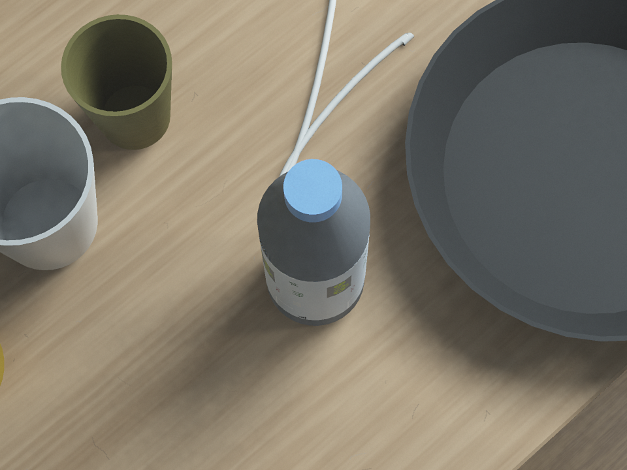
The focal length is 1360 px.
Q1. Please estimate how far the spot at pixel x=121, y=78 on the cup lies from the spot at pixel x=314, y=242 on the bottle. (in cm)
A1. The straight-line distance between the spot at pixel x=121, y=78 on the cup and the spot at pixel x=314, y=242 on the bottle is 23.4 cm.

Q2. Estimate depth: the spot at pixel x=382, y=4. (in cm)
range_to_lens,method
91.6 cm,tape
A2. The depth of the spot at pixel x=382, y=4 is 91.6 cm.

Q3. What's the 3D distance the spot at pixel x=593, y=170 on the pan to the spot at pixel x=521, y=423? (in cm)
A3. A straight line from the spot at pixel x=593, y=170 on the pan to the spot at pixel x=521, y=423 would be 17.2 cm long.

